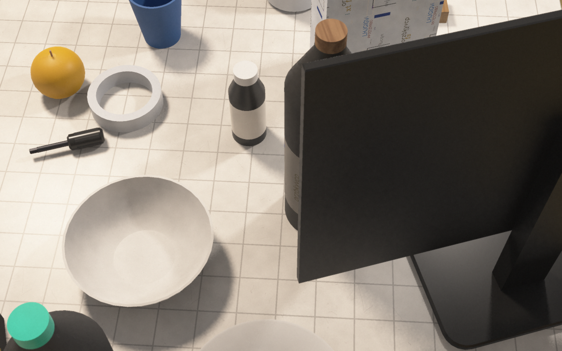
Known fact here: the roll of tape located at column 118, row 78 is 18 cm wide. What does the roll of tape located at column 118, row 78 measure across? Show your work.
True span ≈ 18.0 cm (your figure)
So the width is 18.0 cm.
